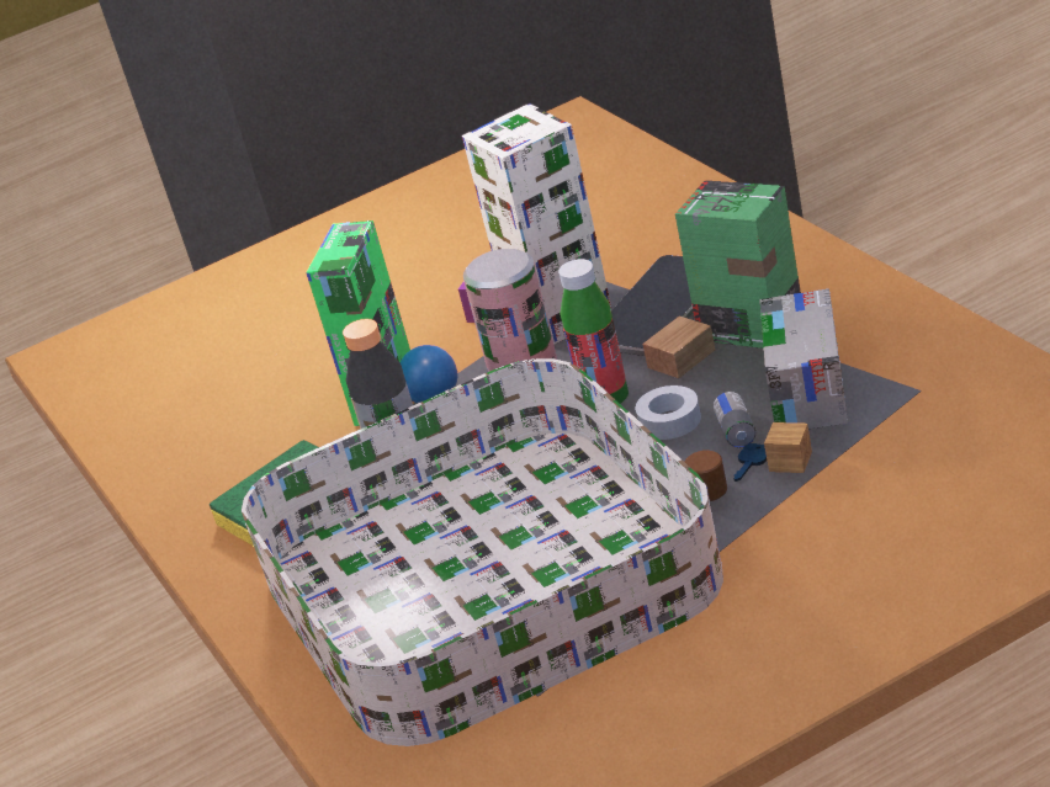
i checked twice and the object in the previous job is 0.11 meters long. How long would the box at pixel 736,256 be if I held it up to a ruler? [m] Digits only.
0.15
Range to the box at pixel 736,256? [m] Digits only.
1.79
